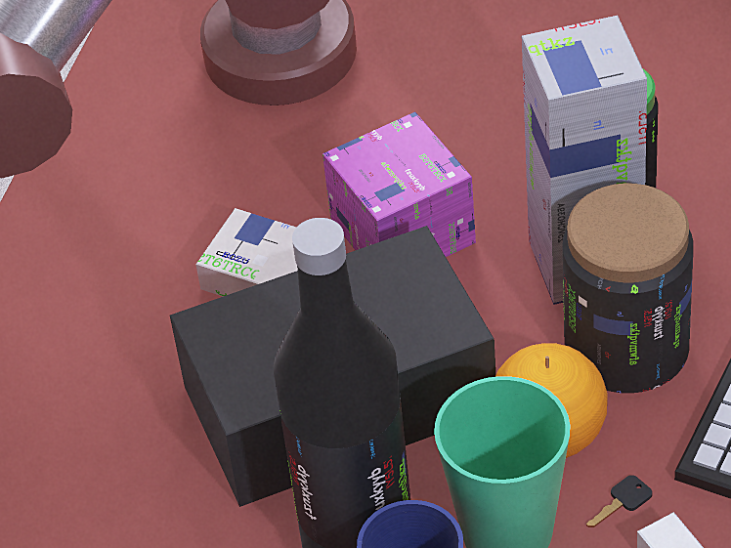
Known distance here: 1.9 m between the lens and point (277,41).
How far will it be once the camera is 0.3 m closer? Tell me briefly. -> That would be 1.6 m.
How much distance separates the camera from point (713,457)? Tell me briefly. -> The camera is 1.63 m from point (713,457).
